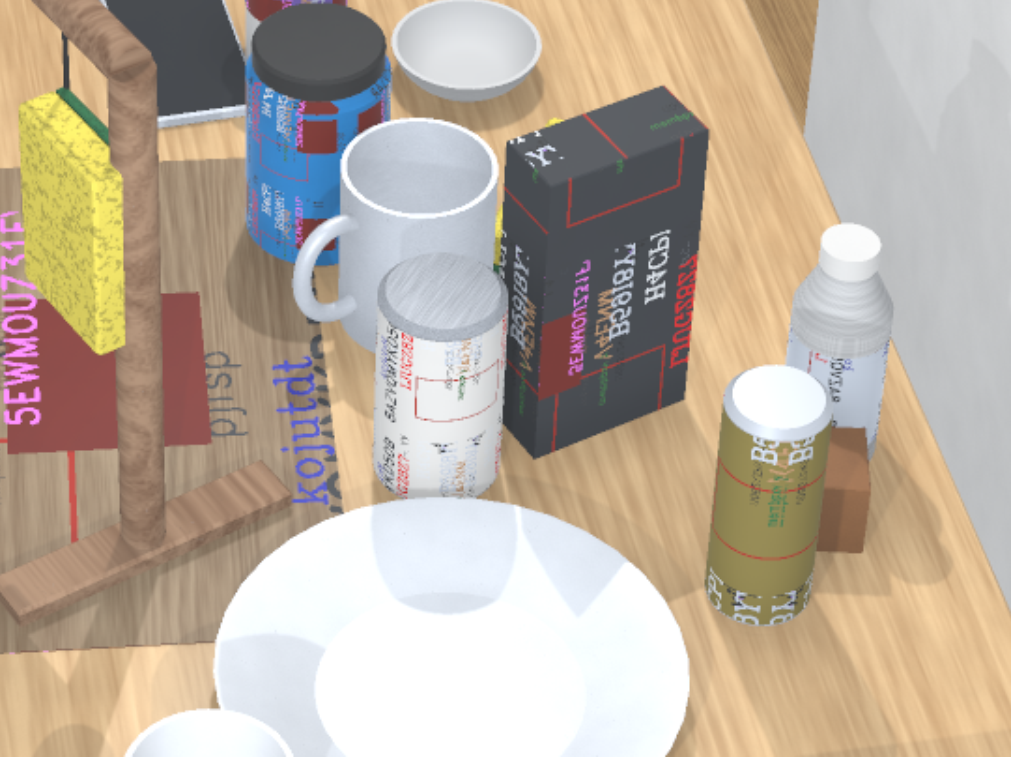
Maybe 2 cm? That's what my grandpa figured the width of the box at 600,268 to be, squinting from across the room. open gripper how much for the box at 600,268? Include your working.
Distance ≈ 193.9 cm
Edge pixels: (499, 267), (693, 277)
Apparent span = √((693 - 499)² + (277 - 267)²) = 194 px
Focal length ≈ 3790 px
Real span = distance · apparent span / focal length = 193.9 · 194 / 3790 = 9.9 cm
